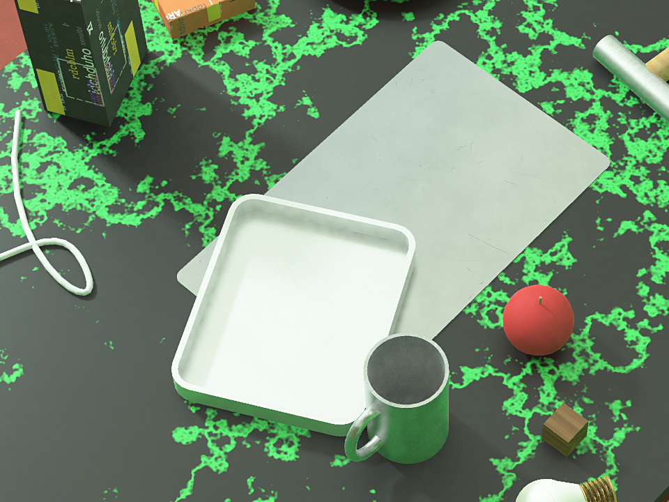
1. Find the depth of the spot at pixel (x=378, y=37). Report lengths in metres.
2 m
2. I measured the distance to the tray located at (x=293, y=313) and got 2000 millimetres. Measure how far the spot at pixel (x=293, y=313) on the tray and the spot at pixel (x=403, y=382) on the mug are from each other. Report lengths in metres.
0.14 m
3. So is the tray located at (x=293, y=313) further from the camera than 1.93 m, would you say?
yes
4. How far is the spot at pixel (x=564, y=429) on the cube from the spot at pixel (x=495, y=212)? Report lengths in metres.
0.26 m
